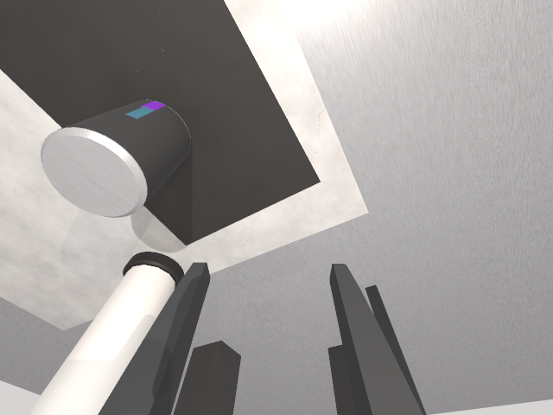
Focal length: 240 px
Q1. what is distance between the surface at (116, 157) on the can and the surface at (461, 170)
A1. Measured in 3D, the distance from the surface at (116, 157) on the can to the surface at (461, 170) is 1.493 meters.

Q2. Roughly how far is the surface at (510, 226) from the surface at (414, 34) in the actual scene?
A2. From the surface at (510, 226) to the surface at (414, 34) it is 1.247 meters.

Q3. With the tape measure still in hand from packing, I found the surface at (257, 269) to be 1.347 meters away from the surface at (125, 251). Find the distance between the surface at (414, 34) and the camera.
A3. Seen from the camera, the surface at (414, 34) lies at a depth of 0.903 meters.

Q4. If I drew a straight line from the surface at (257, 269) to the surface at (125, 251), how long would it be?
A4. Going straight from the surface at (257, 269) to the surface at (125, 251) covers 1.347 meters.

